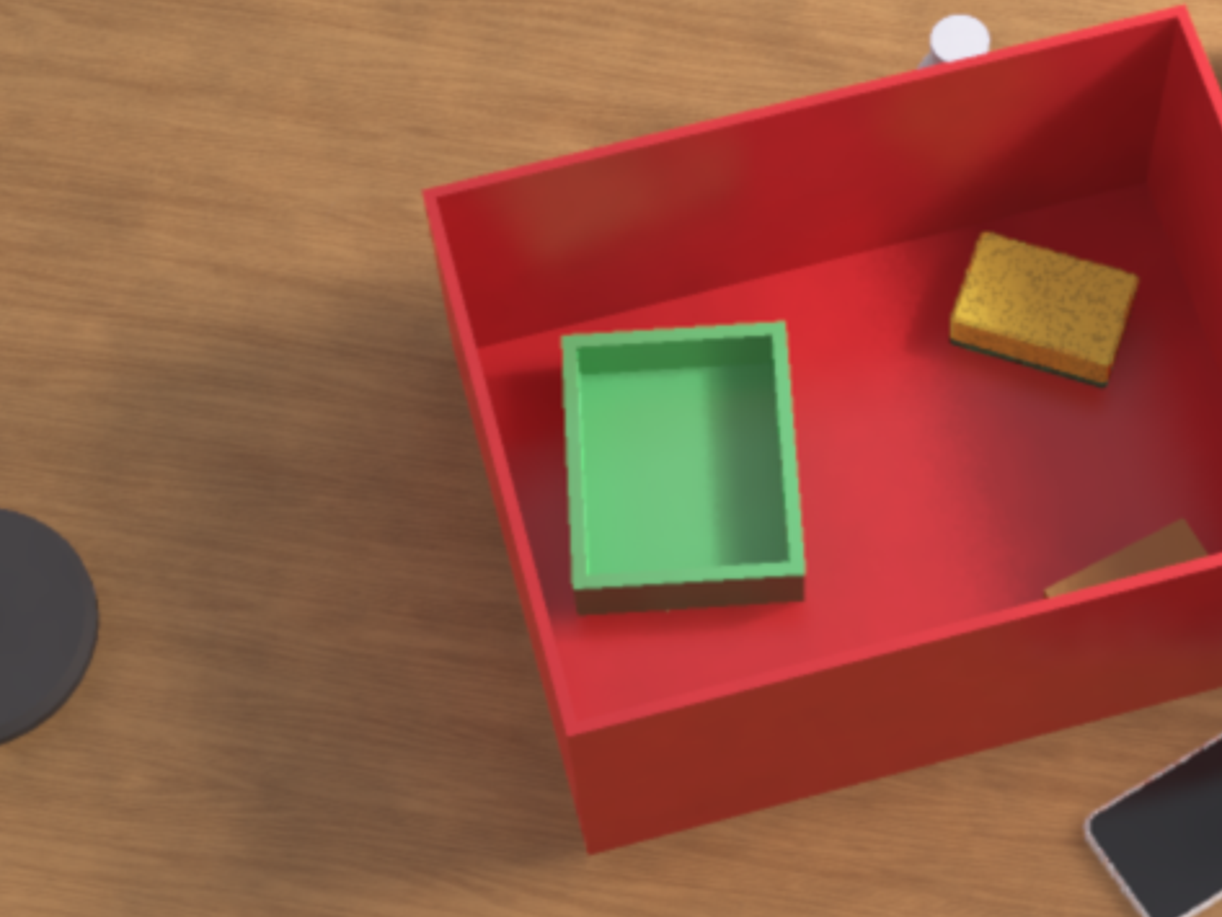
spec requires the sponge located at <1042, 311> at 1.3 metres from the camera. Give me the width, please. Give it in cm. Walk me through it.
Distance ≈ 173.2 cm
Edges: (965, 287), (1122, 332)
Span in the image = √((1122 - 965)² + (332 - 287)²) = 163 px
Focal length ≈ 3250 px
Physical span = distance · span in the image / focal length = 173.2 · 163 / 3250 = 8.7 cm
